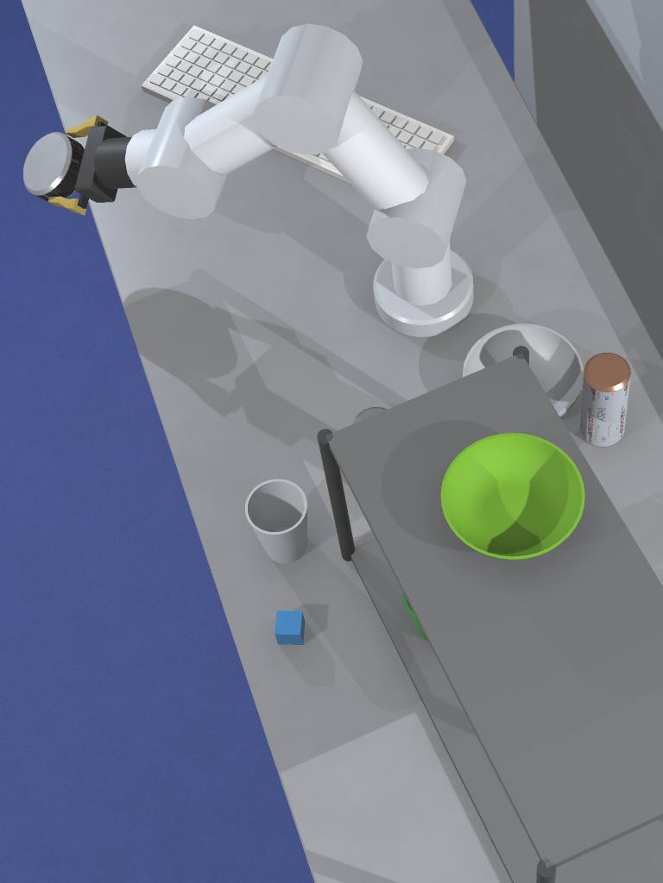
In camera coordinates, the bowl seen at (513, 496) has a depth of 165 centimeters.
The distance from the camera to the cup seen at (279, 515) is 195 centimeters.
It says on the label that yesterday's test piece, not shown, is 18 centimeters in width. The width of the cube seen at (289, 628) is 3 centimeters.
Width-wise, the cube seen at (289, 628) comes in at 3 centimeters.
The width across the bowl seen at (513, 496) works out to 13 centimeters.
